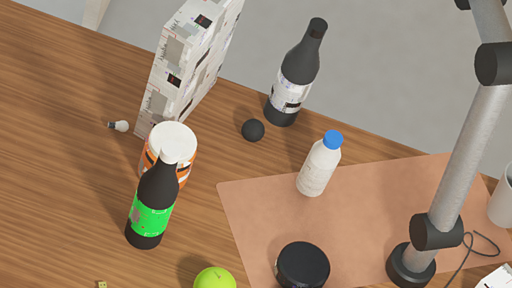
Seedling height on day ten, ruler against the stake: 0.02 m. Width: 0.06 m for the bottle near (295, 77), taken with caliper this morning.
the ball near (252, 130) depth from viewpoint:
2.1 m.
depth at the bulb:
2.06 m.
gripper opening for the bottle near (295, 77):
0.06 m.
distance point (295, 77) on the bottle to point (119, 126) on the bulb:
0.31 m.
